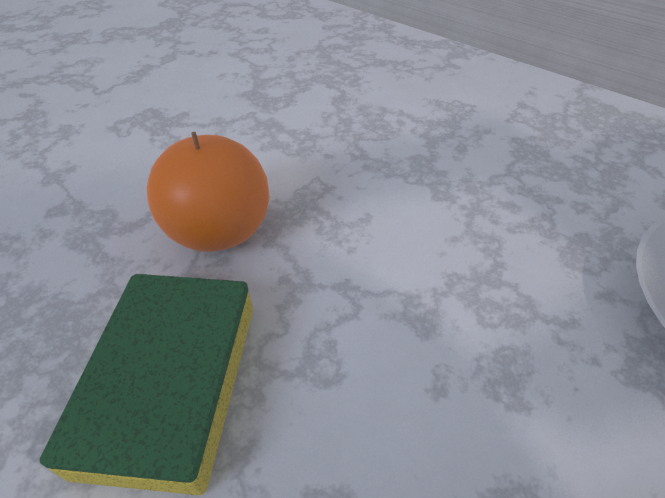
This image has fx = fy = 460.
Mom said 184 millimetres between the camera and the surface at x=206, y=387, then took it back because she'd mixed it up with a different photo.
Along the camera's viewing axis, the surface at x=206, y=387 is 205 millimetres out.
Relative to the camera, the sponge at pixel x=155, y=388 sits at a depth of 205 millimetres.
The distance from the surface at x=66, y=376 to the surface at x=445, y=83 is 390 millimetres.
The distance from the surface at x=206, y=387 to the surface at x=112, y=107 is 317 millimetres.
